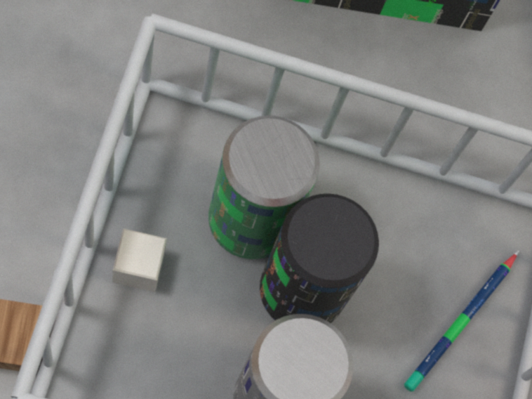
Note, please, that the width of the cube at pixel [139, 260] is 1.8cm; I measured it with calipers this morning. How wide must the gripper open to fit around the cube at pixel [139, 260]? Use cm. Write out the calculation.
Physical size = 1.8 cm, as given
So the width is 1.8 cm.
